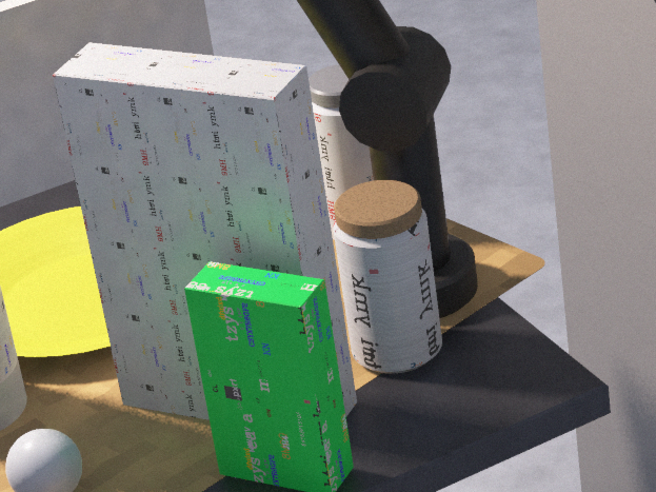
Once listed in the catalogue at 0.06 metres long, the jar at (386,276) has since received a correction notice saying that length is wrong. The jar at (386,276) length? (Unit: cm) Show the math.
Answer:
Distance from the camera ~ 178.9 cm
Edge pixels: (374, 181), (398, 372)
Span in the image = sqrt((398 - 374)**2 + (372 - 181)**2) = 193 px
Focal length ~ 2270 px
True span = distance from the camera * span in the image / focal length = 178.9 * 193 / 2270 = 15.2 cm
